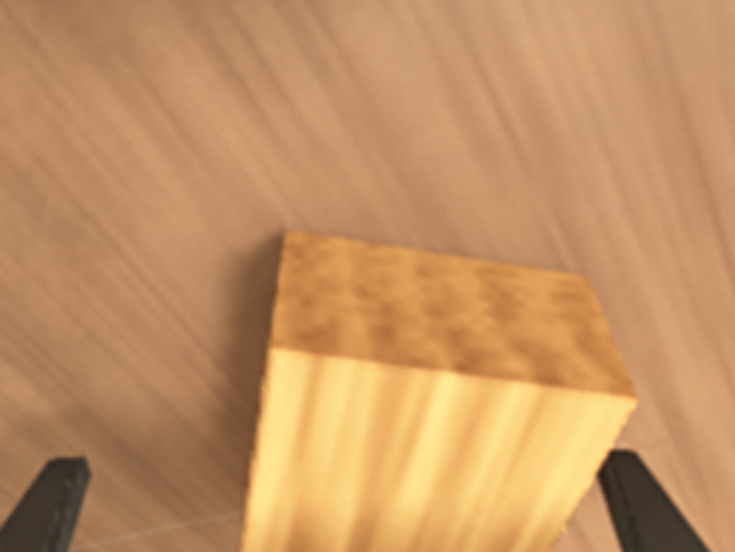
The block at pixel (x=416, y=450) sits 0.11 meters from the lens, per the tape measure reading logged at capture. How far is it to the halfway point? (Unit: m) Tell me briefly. Going by the figure you gave, it's 0.055 meters.
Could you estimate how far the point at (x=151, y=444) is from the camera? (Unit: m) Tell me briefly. 0.152 meters from the camera.
